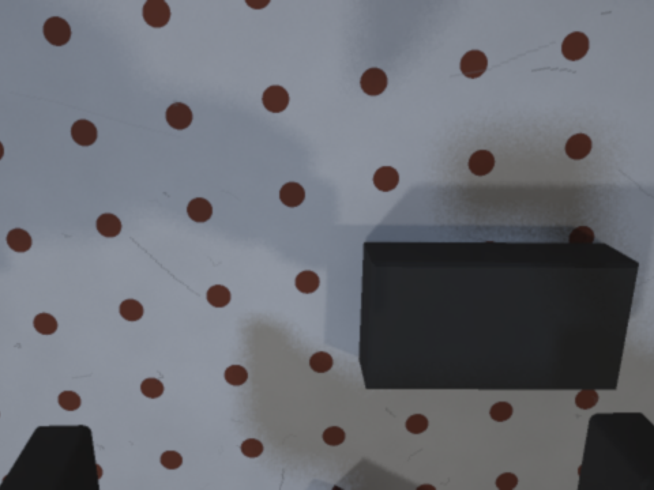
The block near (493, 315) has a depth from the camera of 176 mm.
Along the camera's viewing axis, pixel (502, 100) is 180 mm out.
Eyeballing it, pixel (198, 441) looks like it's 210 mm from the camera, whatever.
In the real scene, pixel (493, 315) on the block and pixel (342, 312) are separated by 47 mm, point to point.
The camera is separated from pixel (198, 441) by 208 mm.
